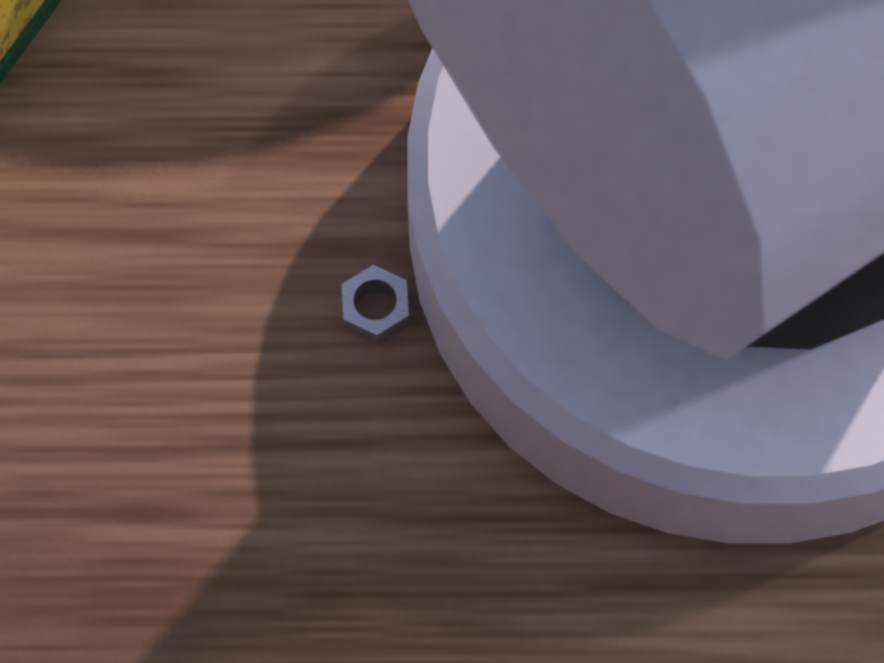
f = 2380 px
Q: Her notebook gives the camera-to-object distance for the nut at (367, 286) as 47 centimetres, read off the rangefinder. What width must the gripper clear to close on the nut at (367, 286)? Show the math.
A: Distance = 47.0 cm (as stated)
Edges: (343, 307), (408, 303)
Apparent span = sqrt((408 - 343)^2 + (307 - 303)^2) = 65 px
Real span = distance * apparent span / focal length = 47.0 * 65 / 2380 = 1.3 cm
